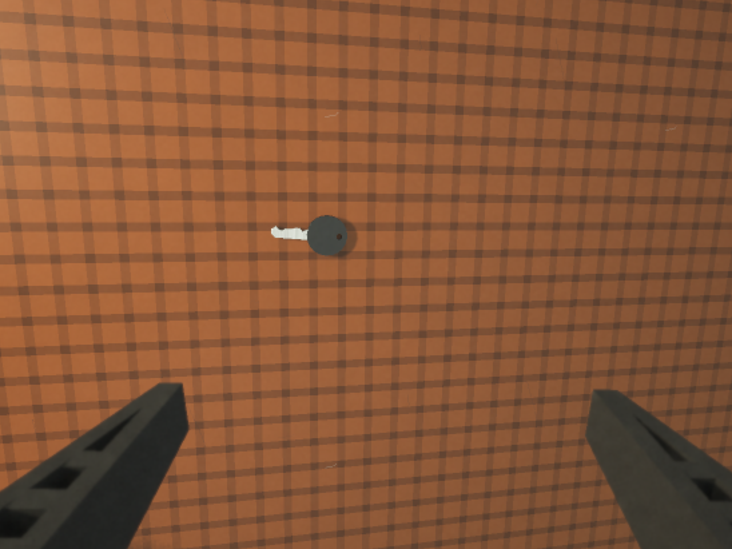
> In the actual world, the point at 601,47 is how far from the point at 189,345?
355 millimetres.
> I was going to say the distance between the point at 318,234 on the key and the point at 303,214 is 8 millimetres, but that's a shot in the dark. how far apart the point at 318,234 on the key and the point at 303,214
17 millimetres.
